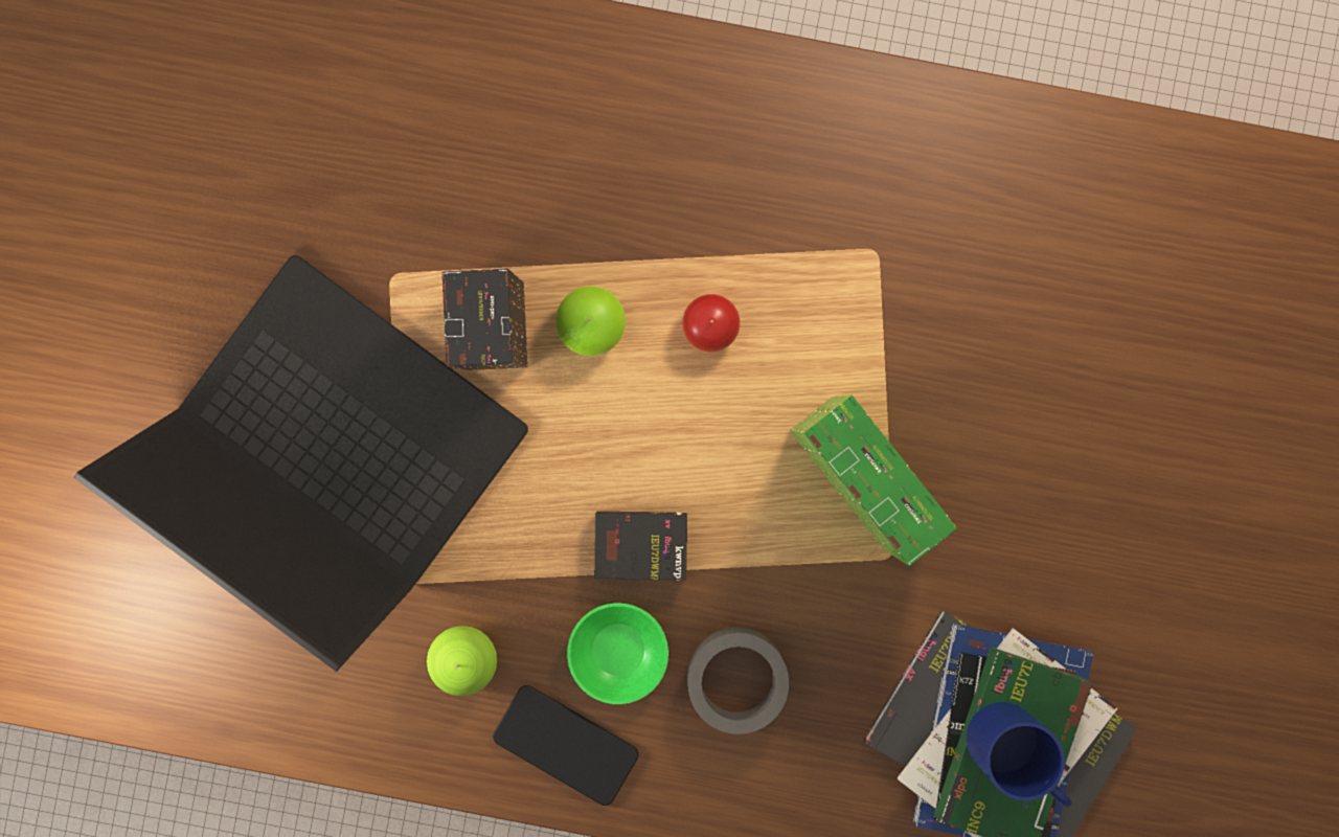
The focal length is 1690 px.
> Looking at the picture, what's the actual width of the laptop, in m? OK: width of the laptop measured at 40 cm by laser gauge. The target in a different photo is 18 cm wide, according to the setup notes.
In reality, the laptop is 0.4 m wide.
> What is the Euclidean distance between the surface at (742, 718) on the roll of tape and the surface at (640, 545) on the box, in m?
Between the surface at (742, 718) on the roll of tape and the surface at (640, 545) on the box, the distance is 0.27 m.
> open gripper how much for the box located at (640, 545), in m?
The box located at (640, 545) has a width of 0.12 m.
